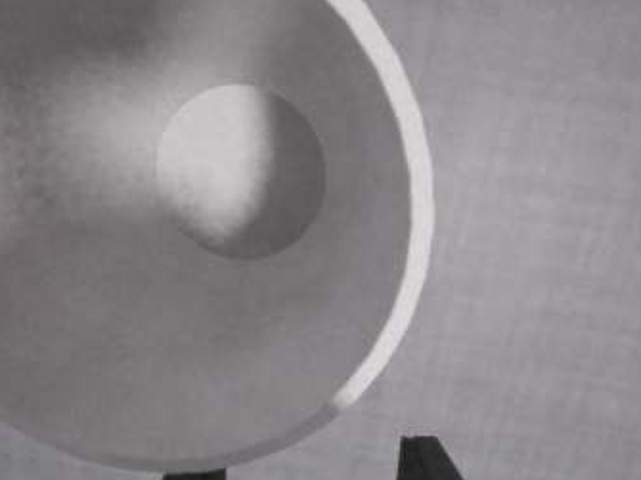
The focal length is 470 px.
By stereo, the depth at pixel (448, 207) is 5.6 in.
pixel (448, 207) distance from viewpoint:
5.6 in
